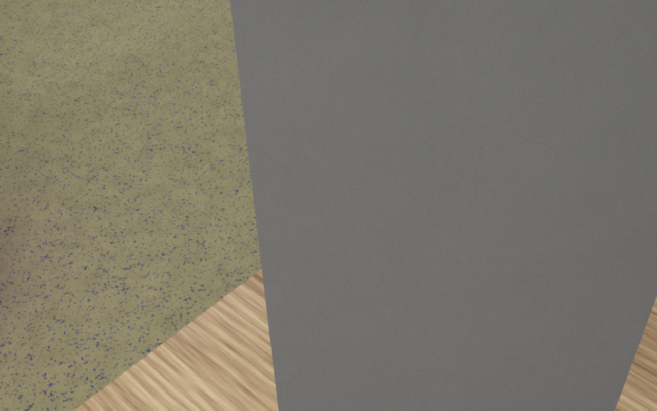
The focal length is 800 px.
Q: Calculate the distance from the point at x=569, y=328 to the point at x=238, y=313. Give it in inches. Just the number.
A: 22
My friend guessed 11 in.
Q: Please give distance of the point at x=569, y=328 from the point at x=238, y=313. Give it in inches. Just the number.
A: 22
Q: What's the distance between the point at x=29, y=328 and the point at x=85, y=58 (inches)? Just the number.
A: 50.7
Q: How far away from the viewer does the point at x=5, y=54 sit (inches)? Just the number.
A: 117.8
